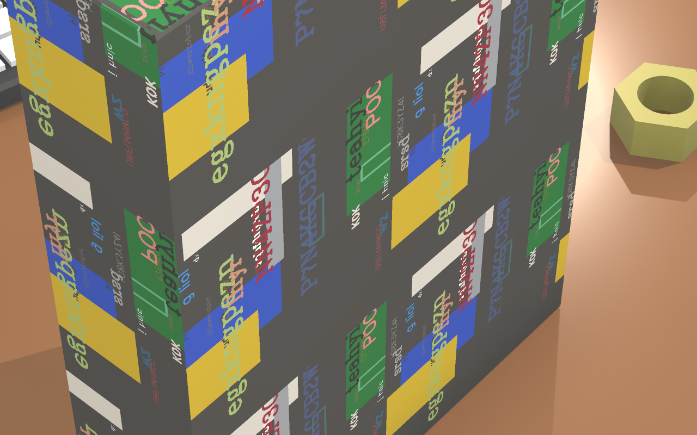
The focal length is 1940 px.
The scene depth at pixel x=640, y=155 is 0.839 meters.
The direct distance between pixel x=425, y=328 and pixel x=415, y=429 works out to 0.055 meters.
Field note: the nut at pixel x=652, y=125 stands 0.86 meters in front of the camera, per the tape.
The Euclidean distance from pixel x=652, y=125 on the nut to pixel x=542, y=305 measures 0.115 meters.
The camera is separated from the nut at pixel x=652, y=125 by 0.86 meters.
